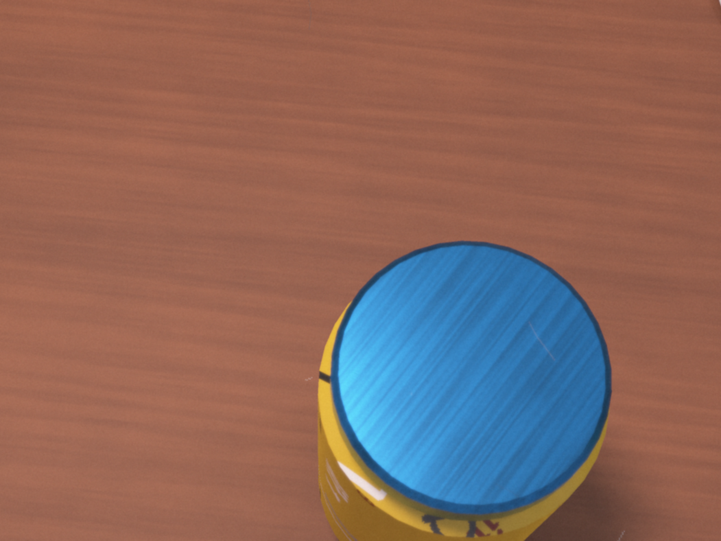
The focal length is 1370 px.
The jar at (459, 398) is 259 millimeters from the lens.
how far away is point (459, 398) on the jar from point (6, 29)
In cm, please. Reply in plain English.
The segment joining point (459, 398) on the jar and point (6, 29) has a length of 21.9 centimetres.
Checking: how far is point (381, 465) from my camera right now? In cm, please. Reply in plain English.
Relative to the camera, point (381, 465) sits at a depth of 25.4 centimetres.
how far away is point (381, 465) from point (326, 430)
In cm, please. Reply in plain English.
Between point (326, 430) and point (381, 465), the distance is 2 centimetres.
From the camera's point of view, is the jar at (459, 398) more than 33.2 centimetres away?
nope
